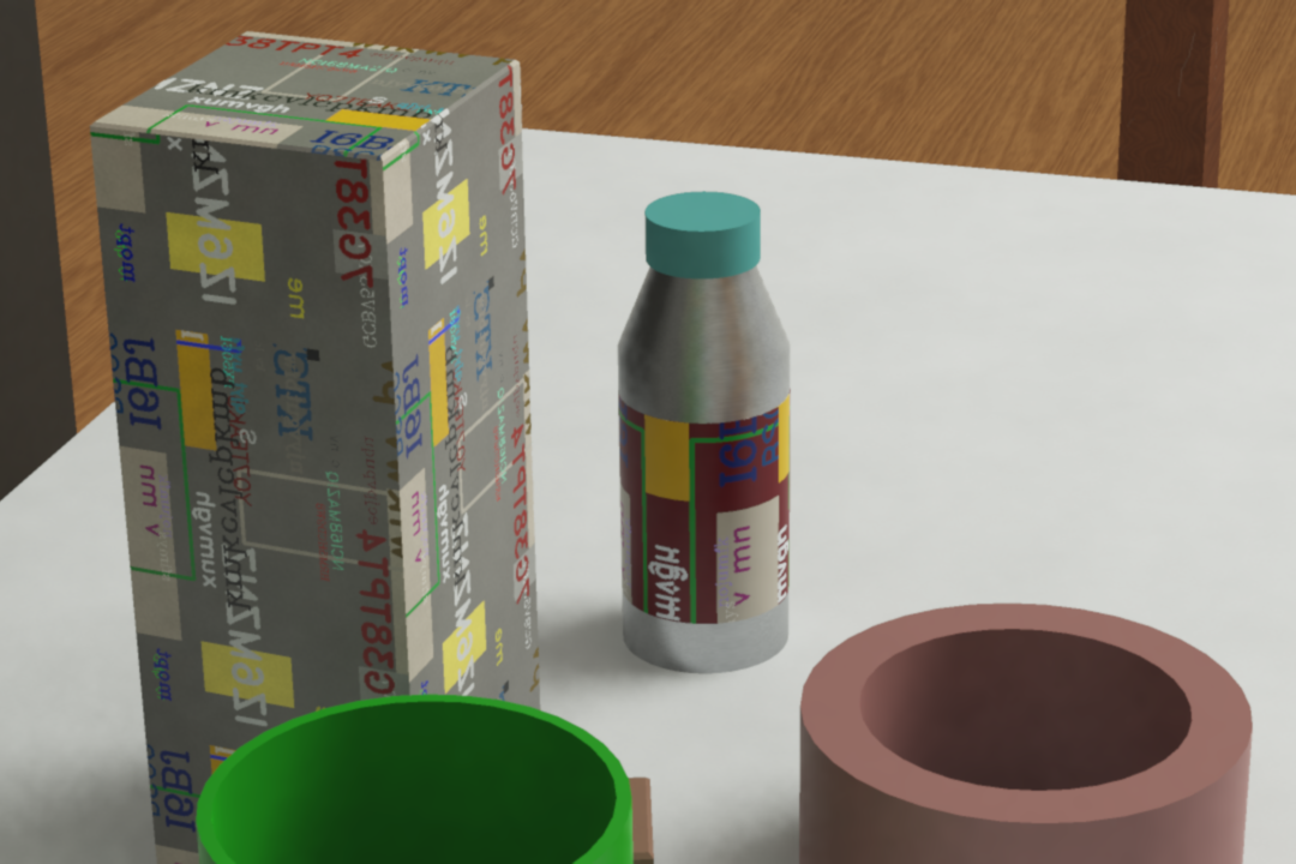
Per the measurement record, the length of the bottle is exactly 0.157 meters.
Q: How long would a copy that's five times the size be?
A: That would be 0.785 meters.
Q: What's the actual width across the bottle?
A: 0.055 meters wide.
